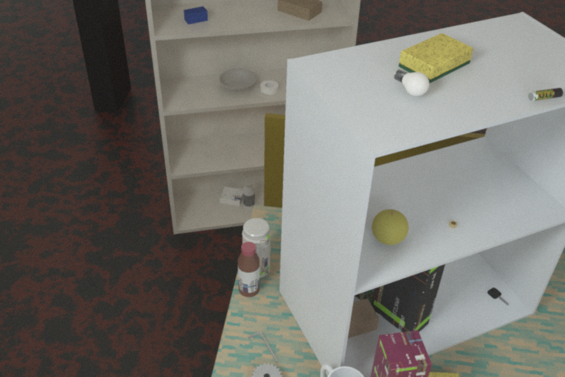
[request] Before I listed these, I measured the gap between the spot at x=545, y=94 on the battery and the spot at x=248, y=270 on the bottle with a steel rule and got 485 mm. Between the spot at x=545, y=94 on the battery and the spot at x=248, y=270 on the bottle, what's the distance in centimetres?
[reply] 48.5 centimeters
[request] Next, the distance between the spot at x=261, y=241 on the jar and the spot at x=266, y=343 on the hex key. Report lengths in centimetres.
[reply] approximately 15.2 centimeters
